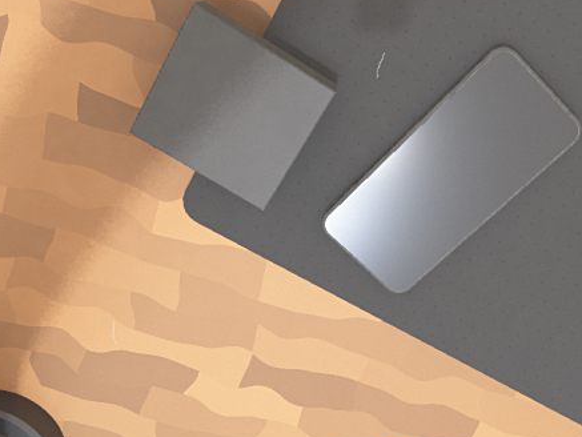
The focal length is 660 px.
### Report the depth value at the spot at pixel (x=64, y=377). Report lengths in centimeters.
Around 45.4 cm

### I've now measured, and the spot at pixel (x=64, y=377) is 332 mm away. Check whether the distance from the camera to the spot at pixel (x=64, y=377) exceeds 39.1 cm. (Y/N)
N

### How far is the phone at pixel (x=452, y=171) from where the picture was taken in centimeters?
Around 27 cm

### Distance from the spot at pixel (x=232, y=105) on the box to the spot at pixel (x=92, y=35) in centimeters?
Around 6.7 cm

